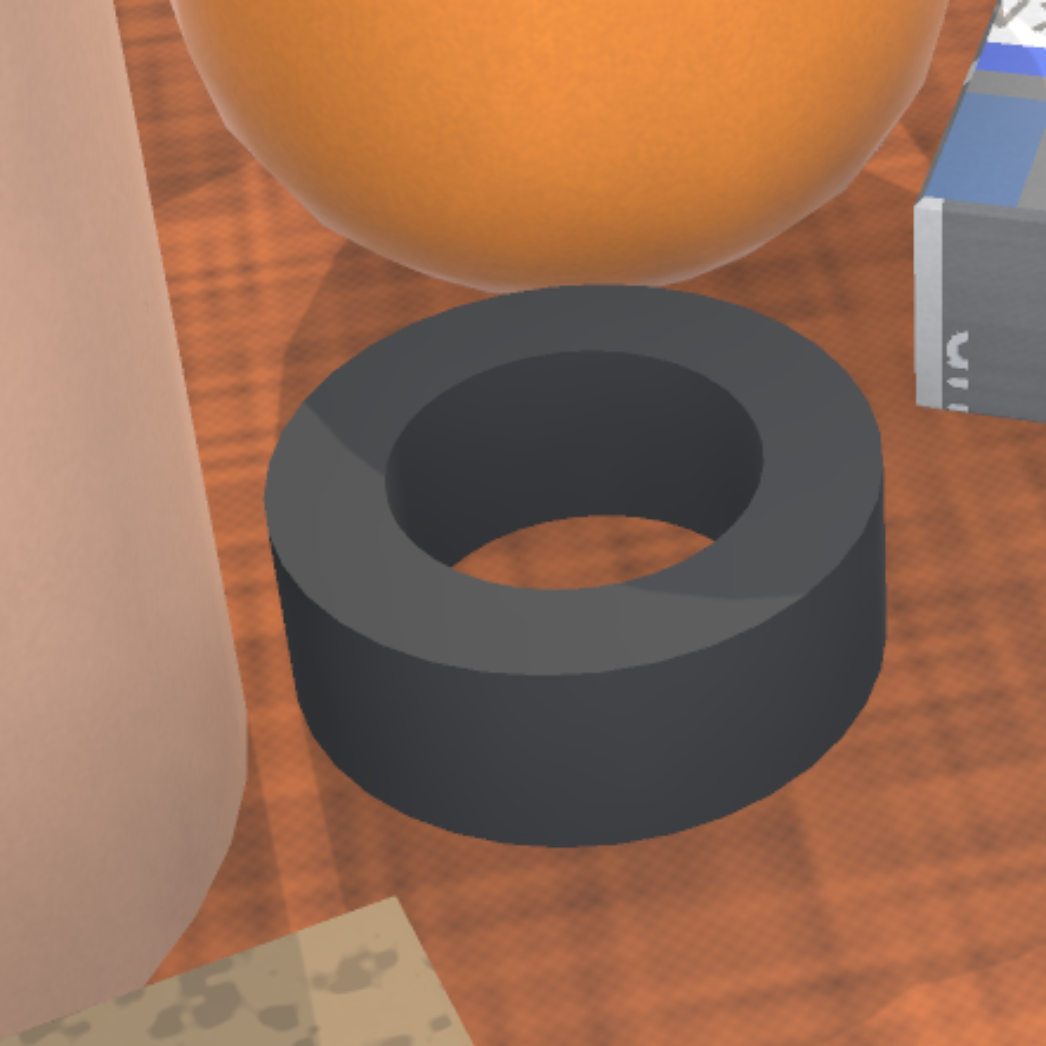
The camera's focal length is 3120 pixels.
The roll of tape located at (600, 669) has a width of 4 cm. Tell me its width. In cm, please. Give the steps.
True size = 4.0 cm (your figure)
So the width is 4.0 cm.
